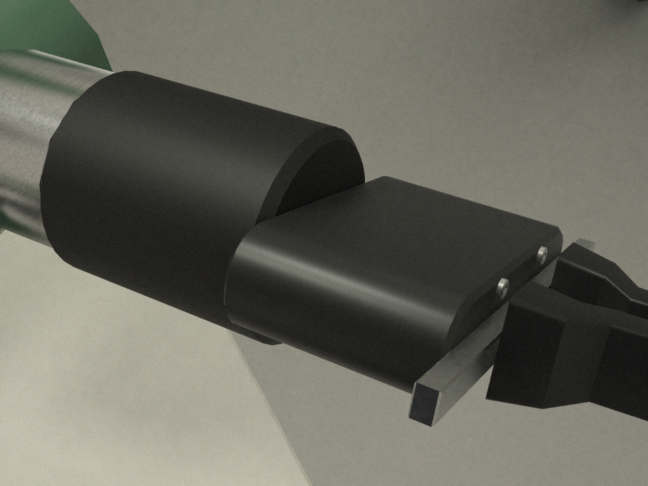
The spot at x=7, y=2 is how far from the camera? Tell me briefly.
Estimated at 316 millimetres.
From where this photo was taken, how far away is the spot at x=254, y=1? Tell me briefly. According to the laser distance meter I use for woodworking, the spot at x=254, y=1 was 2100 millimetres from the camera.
The stated value is 2100 millimetres.
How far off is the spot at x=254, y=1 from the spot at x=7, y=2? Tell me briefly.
It comes to 1835 millimetres.
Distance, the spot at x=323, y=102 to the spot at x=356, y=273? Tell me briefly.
1623 millimetres
